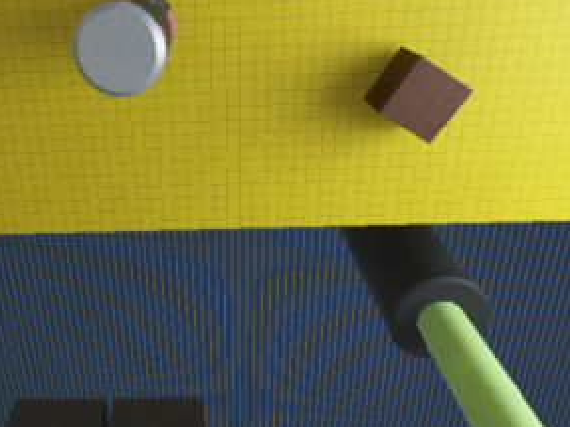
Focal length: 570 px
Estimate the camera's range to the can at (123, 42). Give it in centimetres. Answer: 30.9 centimeters
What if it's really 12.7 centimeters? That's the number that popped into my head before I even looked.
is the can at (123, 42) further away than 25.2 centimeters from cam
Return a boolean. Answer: true
